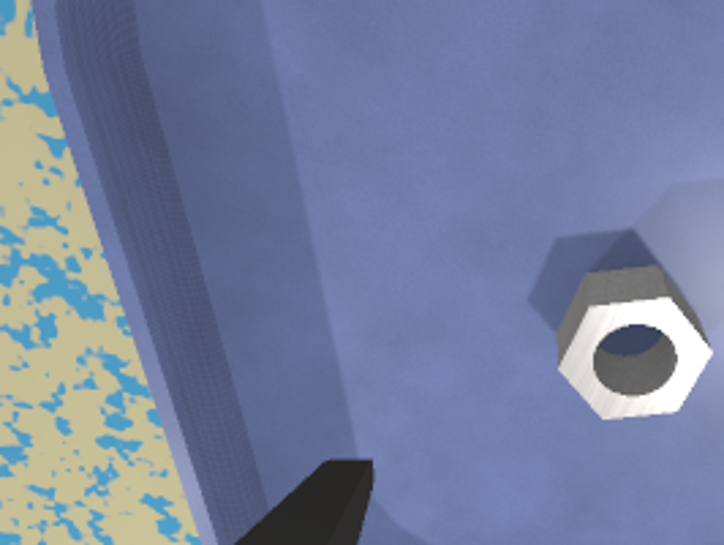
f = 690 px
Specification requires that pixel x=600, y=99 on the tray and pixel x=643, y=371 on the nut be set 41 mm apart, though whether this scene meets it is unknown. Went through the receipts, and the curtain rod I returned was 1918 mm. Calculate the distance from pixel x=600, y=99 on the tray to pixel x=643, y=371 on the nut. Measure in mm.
84 mm

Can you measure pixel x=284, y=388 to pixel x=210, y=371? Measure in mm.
24 mm

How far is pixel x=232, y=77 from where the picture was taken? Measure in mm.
199 mm

